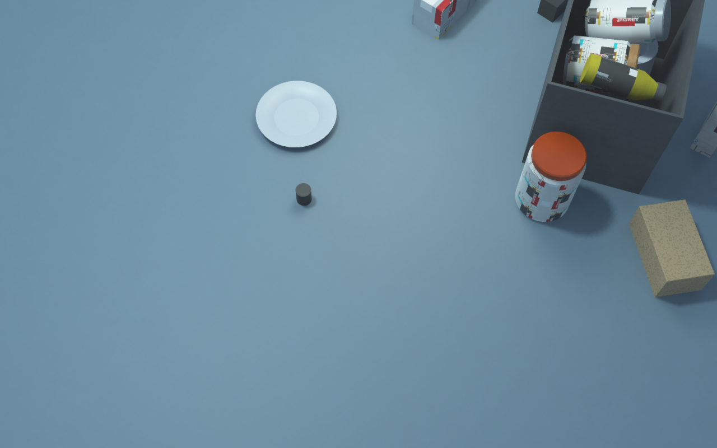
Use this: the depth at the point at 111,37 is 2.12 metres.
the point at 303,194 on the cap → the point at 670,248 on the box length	0.77 metres
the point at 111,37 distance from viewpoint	2.12 metres
